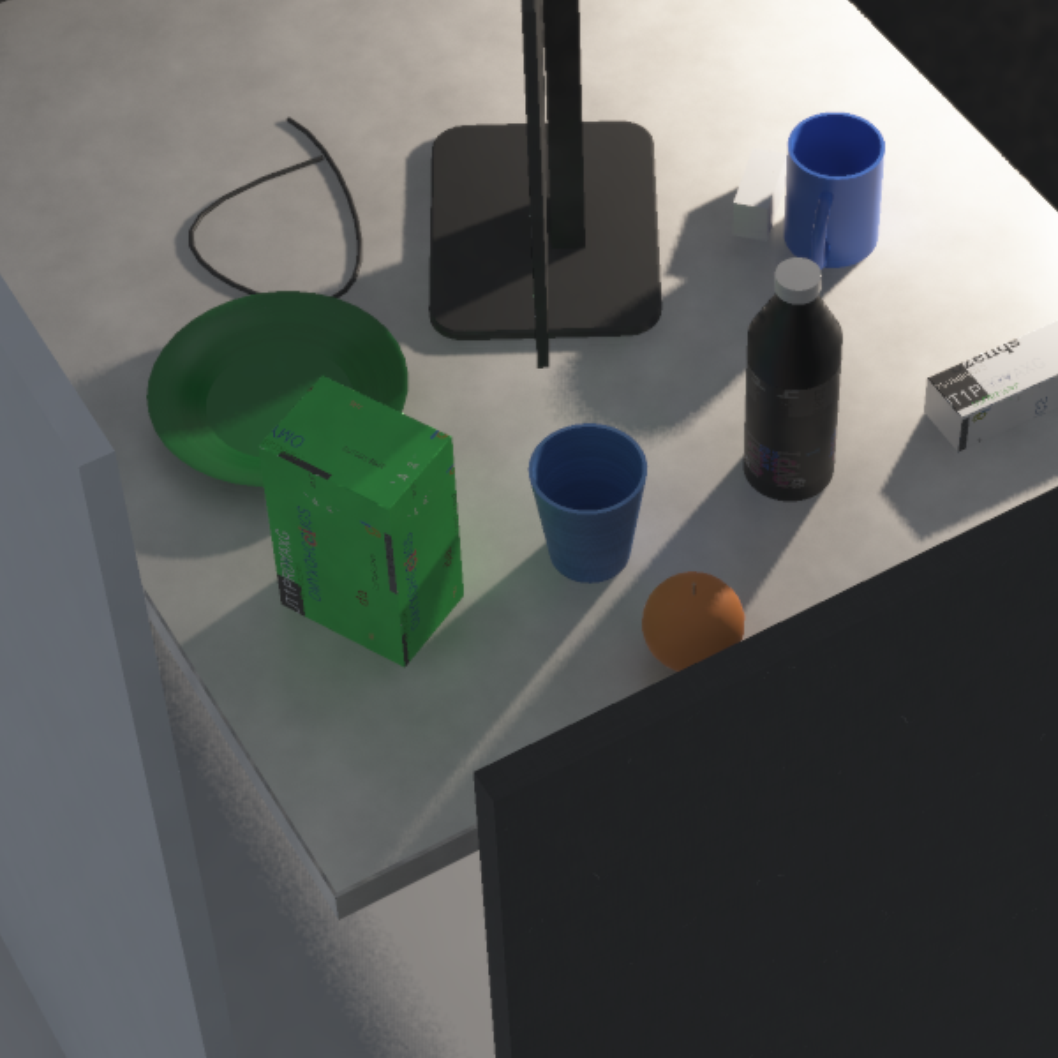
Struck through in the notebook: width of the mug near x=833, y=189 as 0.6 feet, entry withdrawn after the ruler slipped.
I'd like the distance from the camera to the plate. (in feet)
7.4

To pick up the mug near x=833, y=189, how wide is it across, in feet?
0.2

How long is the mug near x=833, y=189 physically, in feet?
0.4

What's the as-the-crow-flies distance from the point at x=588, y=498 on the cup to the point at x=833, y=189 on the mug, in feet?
1

